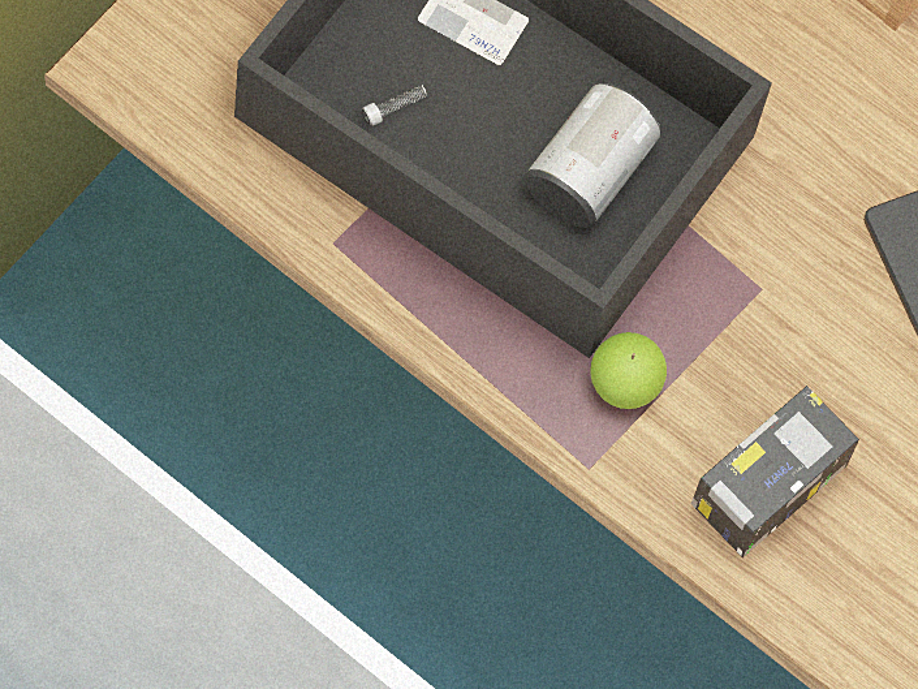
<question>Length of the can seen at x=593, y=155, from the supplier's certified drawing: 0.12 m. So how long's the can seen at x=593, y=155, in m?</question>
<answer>0.12</answer>
